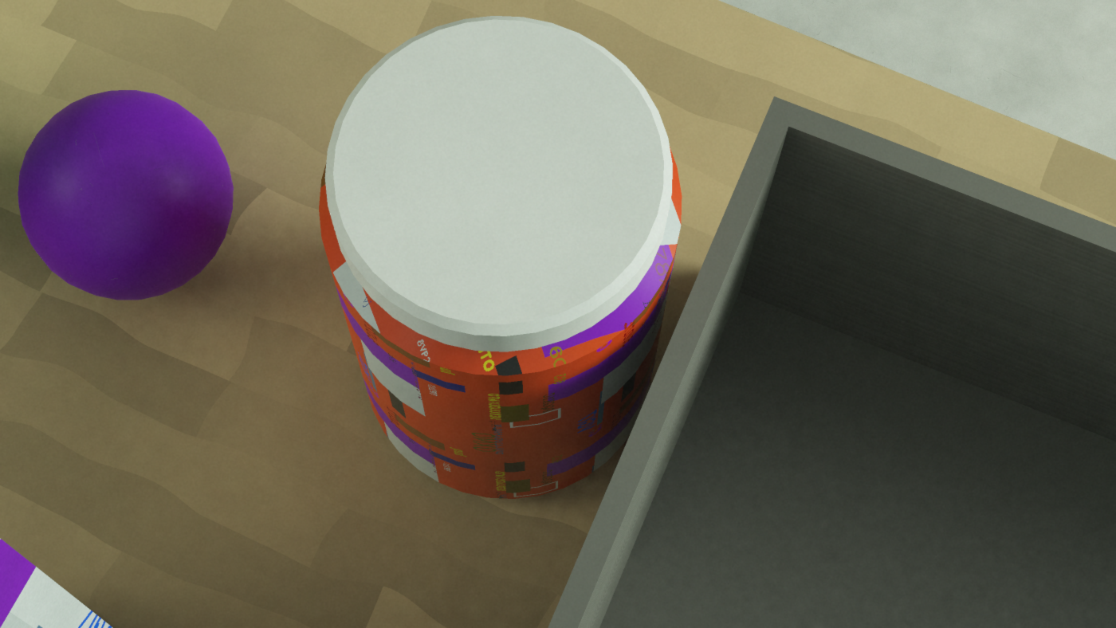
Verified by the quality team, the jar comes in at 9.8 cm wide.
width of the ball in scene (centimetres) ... 7
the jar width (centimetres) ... 9.8
